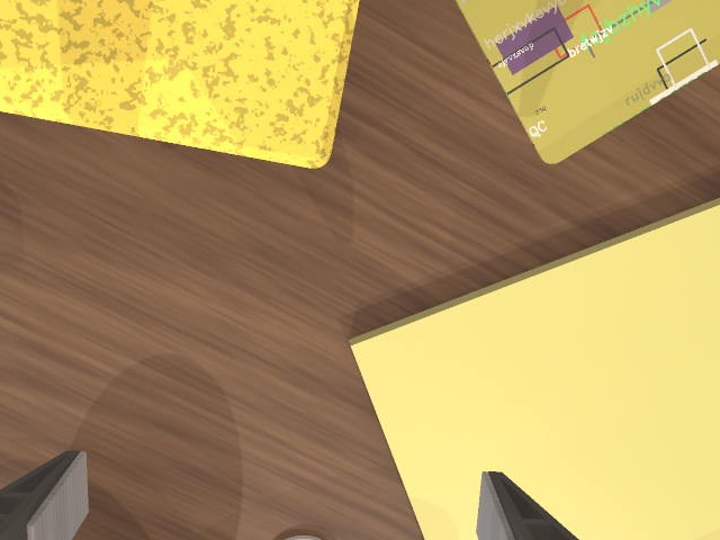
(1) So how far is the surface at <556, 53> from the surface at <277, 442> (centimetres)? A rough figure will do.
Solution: 11 cm.
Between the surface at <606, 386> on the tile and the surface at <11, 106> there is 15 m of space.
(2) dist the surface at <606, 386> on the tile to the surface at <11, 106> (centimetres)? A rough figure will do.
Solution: I think there's been a mix-up: it looks like 15 cm, not 15 m.
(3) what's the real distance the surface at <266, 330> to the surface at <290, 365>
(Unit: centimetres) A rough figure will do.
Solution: 1 cm.
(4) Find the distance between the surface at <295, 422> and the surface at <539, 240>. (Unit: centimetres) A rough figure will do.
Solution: 7 cm.
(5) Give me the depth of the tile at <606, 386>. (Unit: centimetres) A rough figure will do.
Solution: 18 cm.
